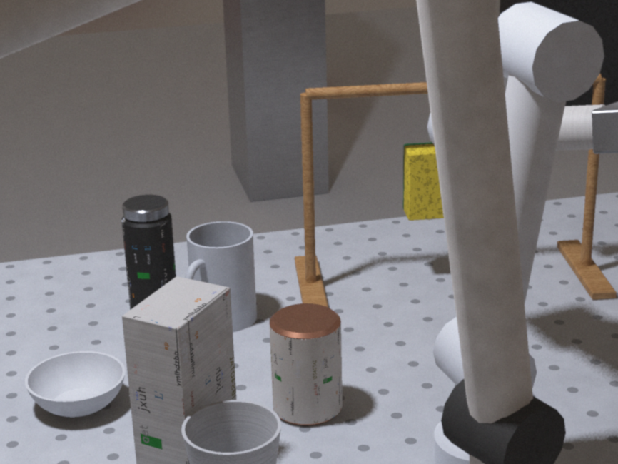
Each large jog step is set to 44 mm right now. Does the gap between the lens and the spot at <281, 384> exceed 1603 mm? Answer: Nope.
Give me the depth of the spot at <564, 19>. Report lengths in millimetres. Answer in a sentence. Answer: The range from the camera to the spot at <564, 19> is 1010 mm.
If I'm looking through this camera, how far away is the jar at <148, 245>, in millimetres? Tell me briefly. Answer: The jar at <148, 245> sits 1439 mm from the camera.
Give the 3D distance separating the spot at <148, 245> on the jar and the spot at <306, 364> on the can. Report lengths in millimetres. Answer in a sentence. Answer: As the crow flies, the spot at <148, 245> on the jar to the spot at <306, 364> on the can is 305 mm.
